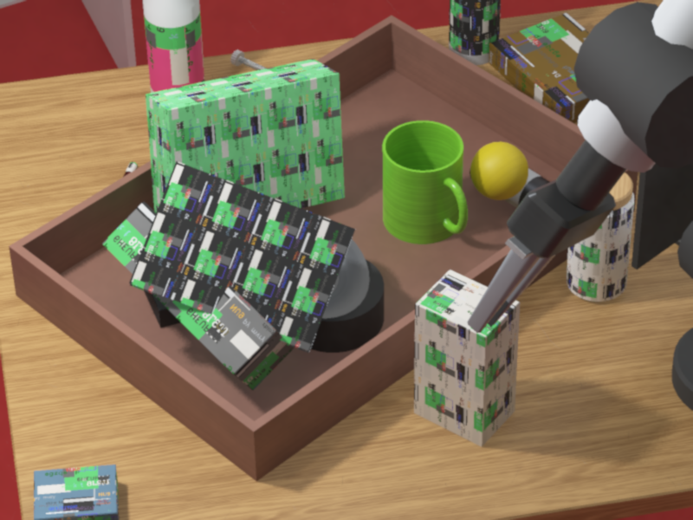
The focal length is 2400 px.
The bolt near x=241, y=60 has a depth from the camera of 9.9 feet.
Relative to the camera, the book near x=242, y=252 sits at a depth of 8.4 feet.
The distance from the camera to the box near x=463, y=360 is 8.1 feet.
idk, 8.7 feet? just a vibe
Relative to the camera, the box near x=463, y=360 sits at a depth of 8.1 feet.
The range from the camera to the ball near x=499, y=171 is 8.9 feet.
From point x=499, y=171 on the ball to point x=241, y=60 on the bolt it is 1.5 feet.
